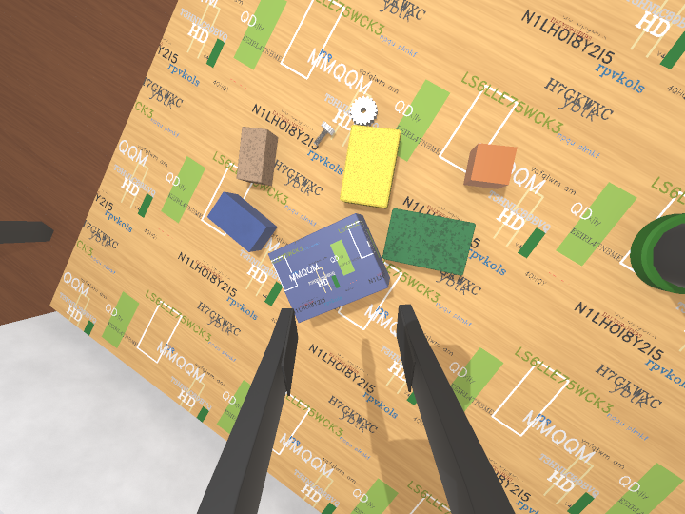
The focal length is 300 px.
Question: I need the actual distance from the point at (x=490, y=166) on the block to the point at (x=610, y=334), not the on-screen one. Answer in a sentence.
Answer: Between the point at (x=490, y=166) on the block and the point at (x=610, y=334), the distance is 257 mm.

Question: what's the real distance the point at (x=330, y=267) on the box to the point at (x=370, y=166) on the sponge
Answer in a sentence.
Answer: The segment joining the point at (x=330, y=267) on the box and the point at (x=370, y=166) on the sponge has a length of 135 mm.

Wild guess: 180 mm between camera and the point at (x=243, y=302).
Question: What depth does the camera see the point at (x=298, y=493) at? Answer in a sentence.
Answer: The distance between the lens and the point at (x=298, y=493) is 471 mm.

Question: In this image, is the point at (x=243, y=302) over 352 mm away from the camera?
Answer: Yes.

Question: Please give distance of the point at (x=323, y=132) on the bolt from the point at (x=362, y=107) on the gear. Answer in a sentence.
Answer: The 3D distance between the point at (x=323, y=132) on the bolt and the point at (x=362, y=107) on the gear comes to 59 mm.

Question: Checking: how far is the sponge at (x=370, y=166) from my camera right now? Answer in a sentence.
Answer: The camera sees the sponge at (x=370, y=166) at a depth of 369 mm.

